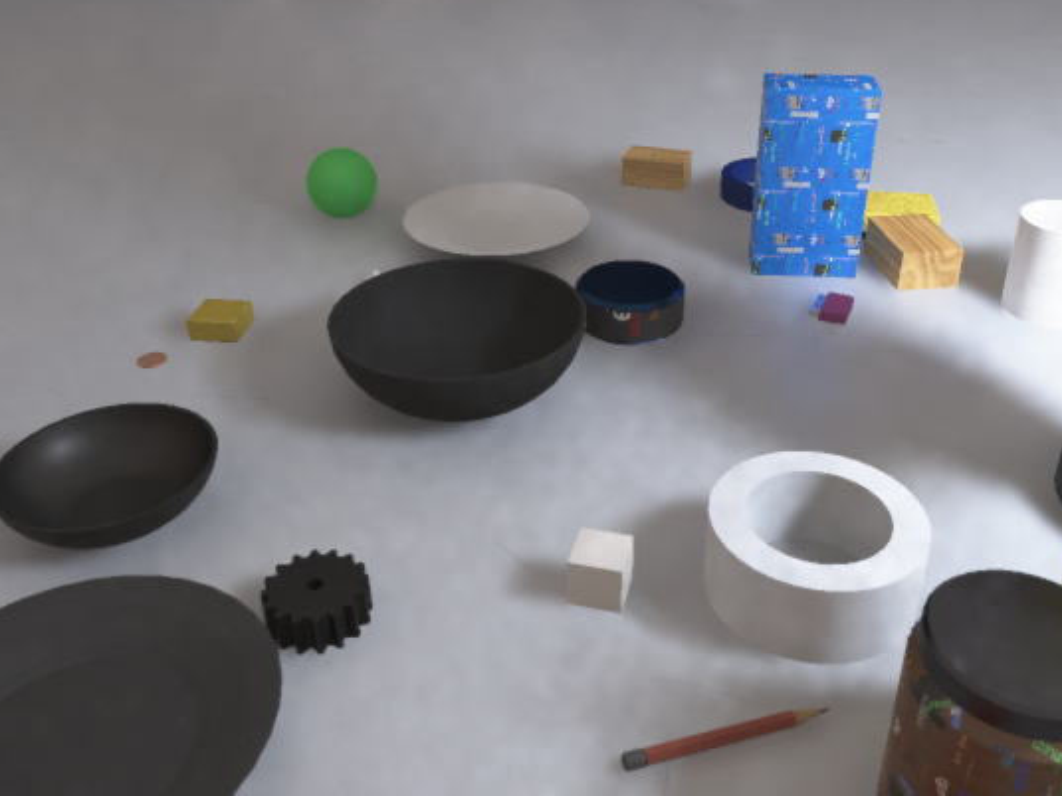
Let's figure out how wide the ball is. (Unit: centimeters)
6 centimeters
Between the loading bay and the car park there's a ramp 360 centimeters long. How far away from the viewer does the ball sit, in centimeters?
It's roughly 97.4 centimeters from the lens.
